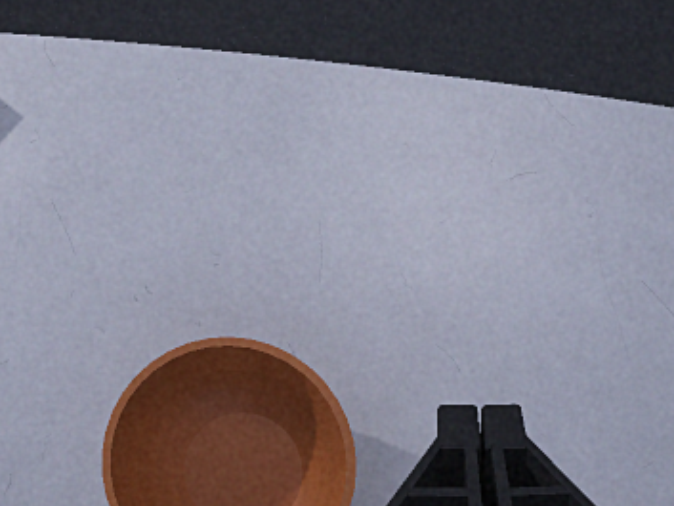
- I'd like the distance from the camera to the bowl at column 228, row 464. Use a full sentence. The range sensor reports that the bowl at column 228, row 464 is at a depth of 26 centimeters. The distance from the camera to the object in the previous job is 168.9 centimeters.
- The camera sees the bowl at column 228, row 464 at a depth of 26 centimeters.
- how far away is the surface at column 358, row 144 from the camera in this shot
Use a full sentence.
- In camera coordinates, the surface at column 358, row 144 has a depth of 31.7 centimeters.
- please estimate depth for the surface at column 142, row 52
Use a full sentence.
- Seen from the camera, the surface at column 142, row 52 lies at a depth of 34.8 centimeters.
